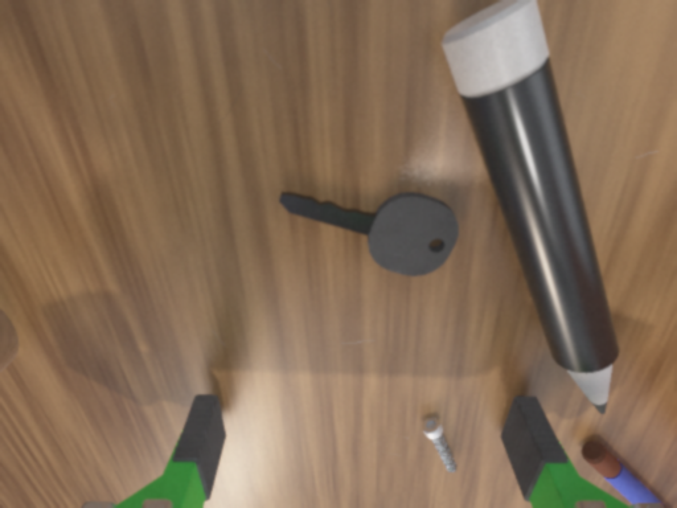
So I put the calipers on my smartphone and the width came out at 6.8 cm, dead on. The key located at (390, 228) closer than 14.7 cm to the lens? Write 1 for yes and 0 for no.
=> 1
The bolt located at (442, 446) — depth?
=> about 13.8 cm
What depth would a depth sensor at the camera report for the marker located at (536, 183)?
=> about 7.9 cm
